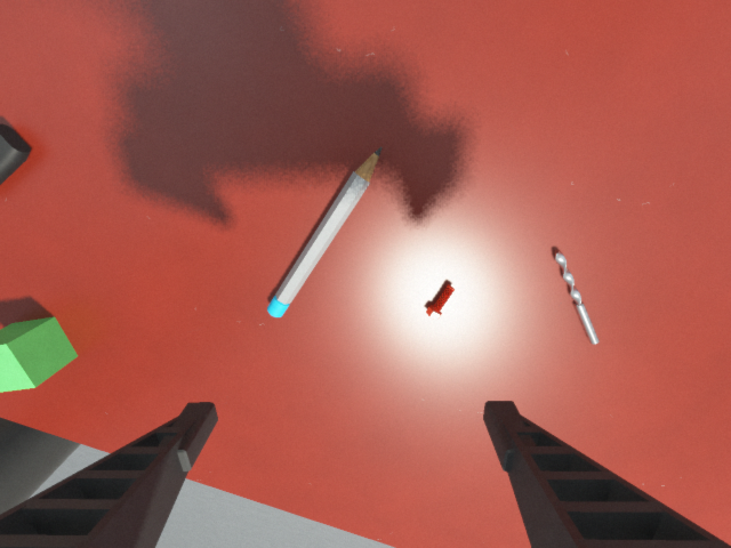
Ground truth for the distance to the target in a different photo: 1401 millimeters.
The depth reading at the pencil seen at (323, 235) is 172 millimeters.
